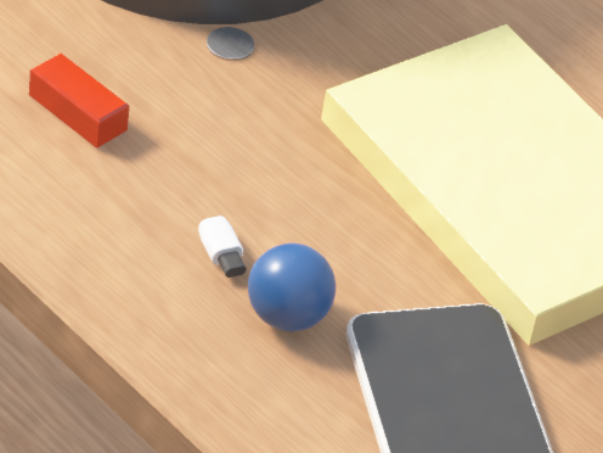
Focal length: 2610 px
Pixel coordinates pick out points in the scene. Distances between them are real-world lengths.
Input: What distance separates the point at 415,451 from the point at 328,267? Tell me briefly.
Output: ~96 millimeters
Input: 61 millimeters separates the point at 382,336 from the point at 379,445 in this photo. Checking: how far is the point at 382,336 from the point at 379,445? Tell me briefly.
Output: From what you told me, 61 millimeters.
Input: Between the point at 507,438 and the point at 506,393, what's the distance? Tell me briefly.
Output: It comes to 27 millimeters.
